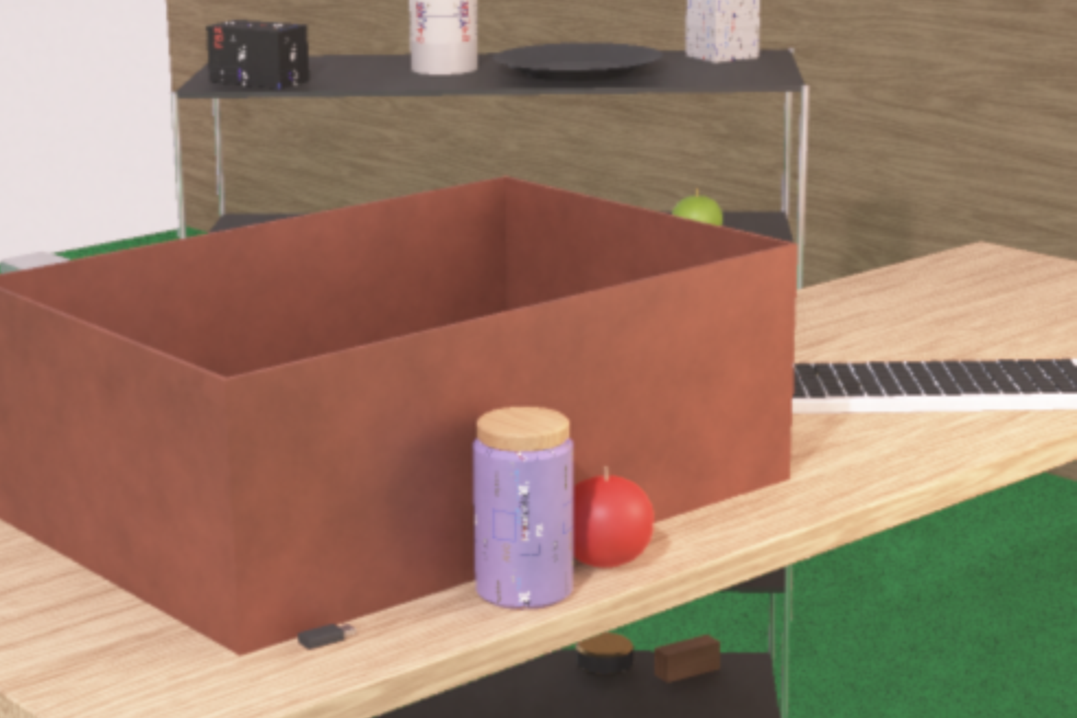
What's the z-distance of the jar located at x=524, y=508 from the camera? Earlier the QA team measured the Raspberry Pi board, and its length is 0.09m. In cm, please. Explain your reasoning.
Actual size ~ 15.9 cm
Endpoints: (523, 408), (523, 609)
Apparent size = 609 - 408 = 201 px
Focal length ~ 2220 px
Distance from the camera = focal length * actual size / apparent size = 2220 * 15.9 / 201 = 175.6 cm
